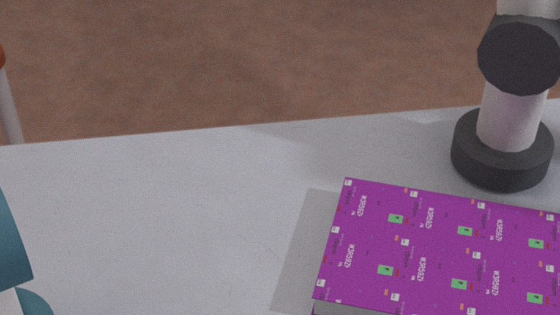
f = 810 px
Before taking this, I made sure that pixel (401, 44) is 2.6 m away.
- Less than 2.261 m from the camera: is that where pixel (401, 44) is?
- No
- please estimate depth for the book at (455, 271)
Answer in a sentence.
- The camera sees the book at (455, 271) at a depth of 0.771 m.
